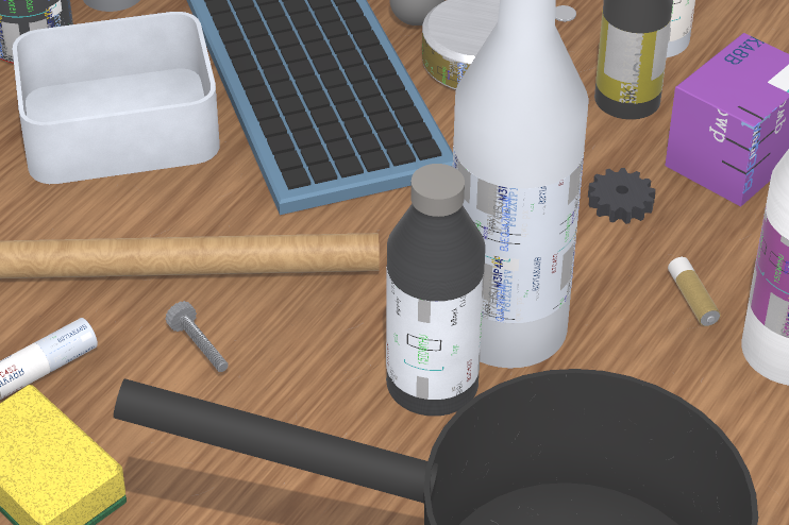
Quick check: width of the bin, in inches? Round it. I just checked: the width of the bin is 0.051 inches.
I think there's been a mix-up: it looks like 6 inches, not 0.051 inches.
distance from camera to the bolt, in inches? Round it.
Approximately 46 inches
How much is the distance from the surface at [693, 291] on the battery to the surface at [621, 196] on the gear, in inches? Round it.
Approximately 4 inches
